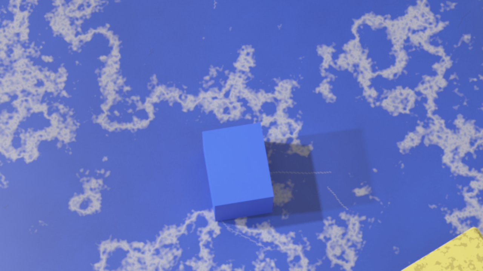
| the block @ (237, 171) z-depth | 98 cm. |
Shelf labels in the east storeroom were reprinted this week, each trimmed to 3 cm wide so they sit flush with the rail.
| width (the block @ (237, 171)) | 4 cm. |
